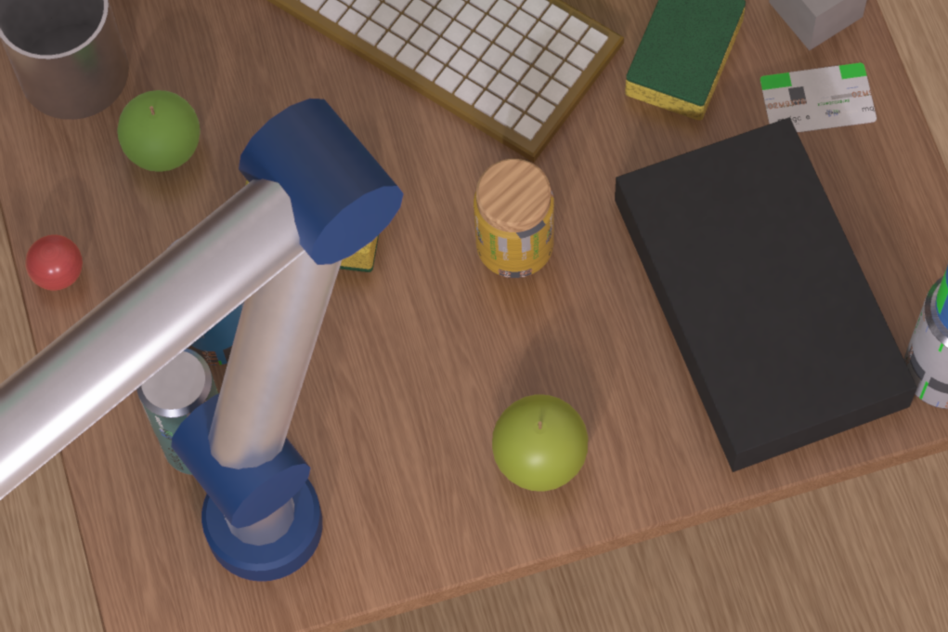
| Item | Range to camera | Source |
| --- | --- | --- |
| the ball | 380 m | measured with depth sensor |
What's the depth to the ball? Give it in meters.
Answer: It looks closer to 1.85 m, so I'd double-check that 380 m.
